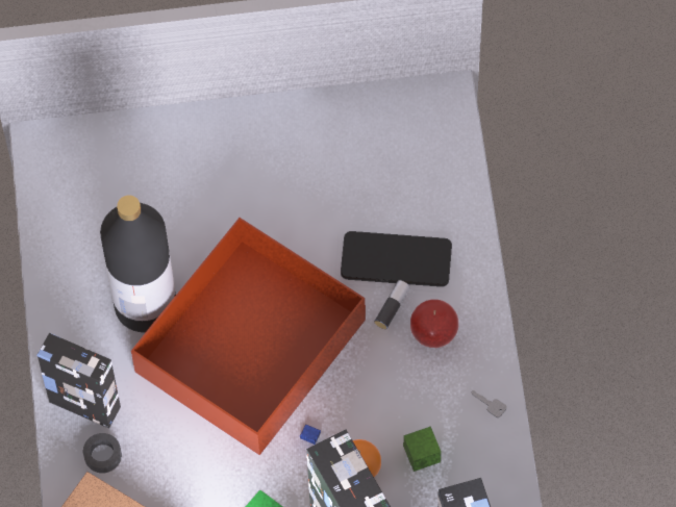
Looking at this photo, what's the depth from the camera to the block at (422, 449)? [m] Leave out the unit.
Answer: 4.21
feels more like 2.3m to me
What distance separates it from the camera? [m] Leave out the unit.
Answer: 4.21
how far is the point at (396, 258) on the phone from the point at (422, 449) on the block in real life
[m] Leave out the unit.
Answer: 0.31
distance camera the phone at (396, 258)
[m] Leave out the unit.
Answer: 4.37
